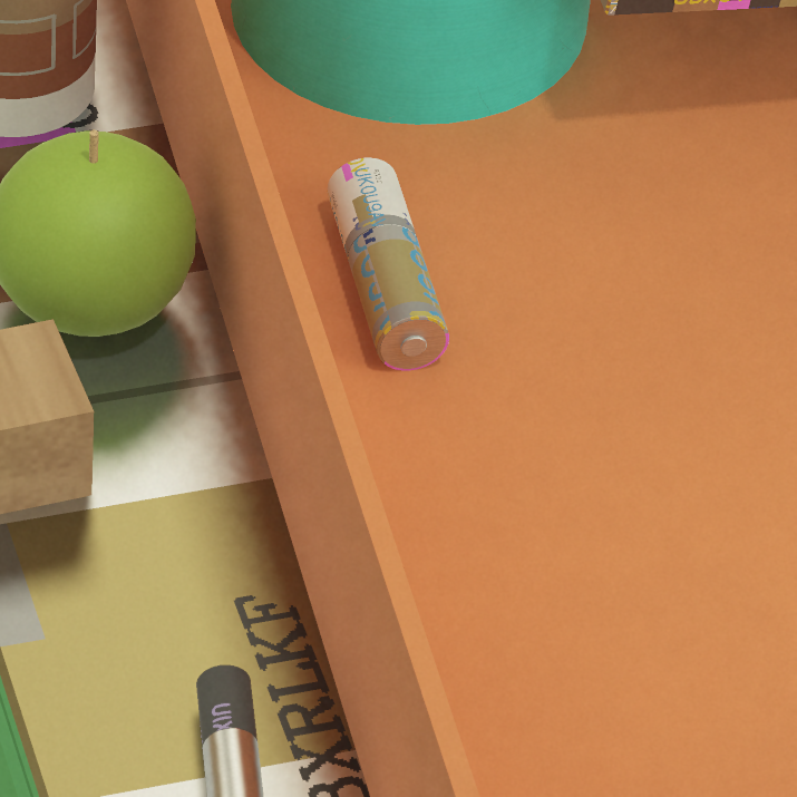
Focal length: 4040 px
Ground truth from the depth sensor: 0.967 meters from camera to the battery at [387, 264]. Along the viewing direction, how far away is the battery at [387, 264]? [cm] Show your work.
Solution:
Depth = 96.7 cm (as stated)
There's nothing to calculate: the depth is 96.7 cm.
